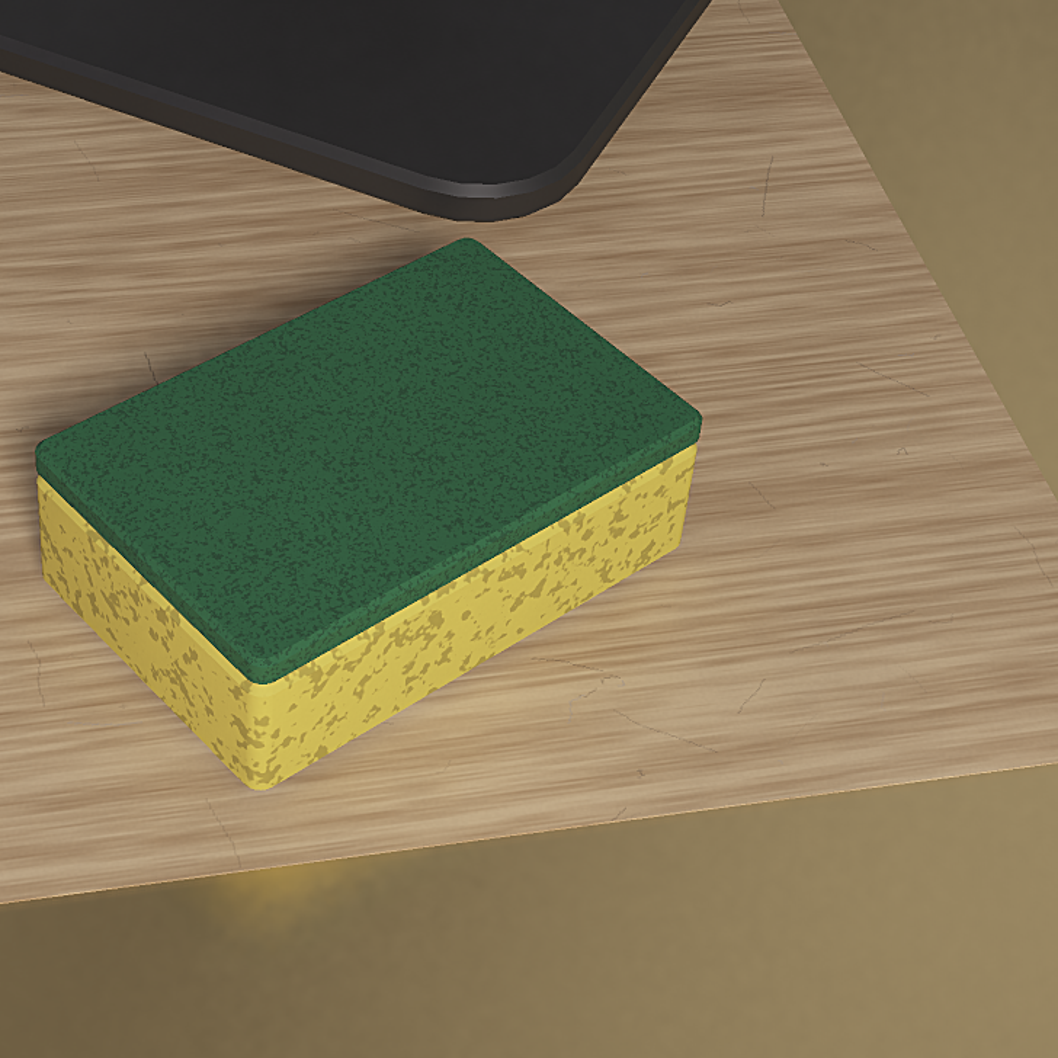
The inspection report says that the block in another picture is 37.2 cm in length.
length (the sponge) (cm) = 10.6
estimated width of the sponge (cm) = 7.1
